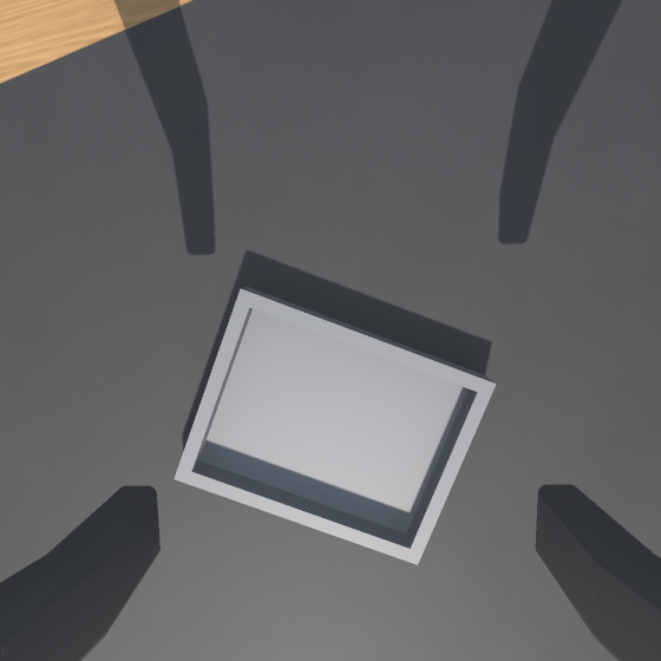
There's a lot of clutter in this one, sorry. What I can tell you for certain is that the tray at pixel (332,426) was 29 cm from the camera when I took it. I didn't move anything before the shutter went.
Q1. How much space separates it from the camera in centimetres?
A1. 29

